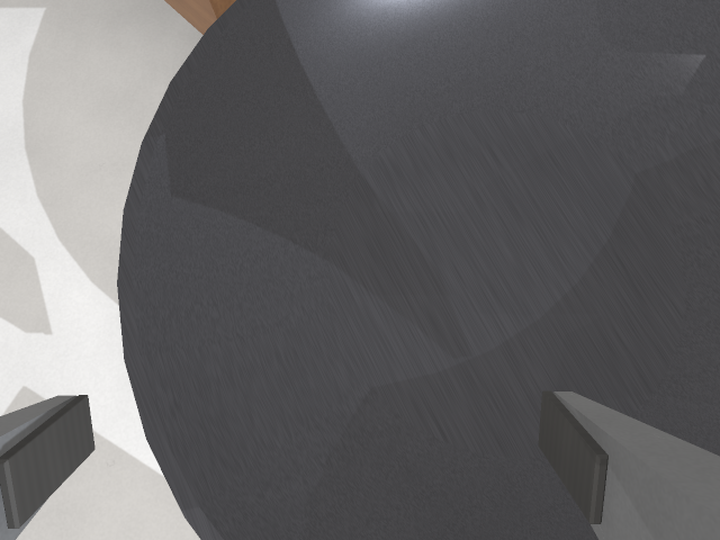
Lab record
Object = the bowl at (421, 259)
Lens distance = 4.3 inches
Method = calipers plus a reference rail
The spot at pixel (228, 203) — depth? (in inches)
3.8 inches
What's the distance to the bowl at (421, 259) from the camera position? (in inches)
4.3 inches
